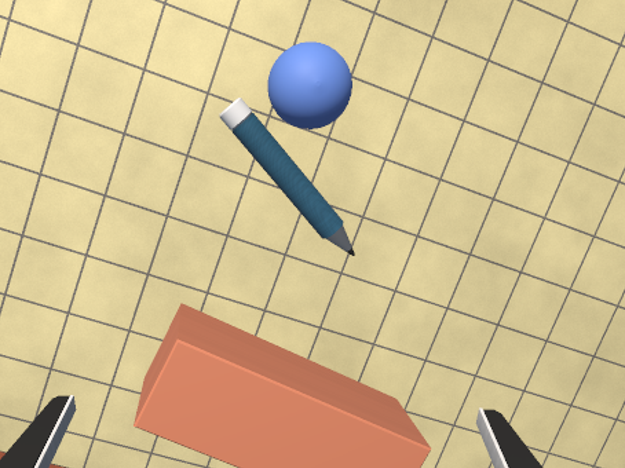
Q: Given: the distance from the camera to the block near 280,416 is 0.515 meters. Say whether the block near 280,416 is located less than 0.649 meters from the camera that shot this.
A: yes
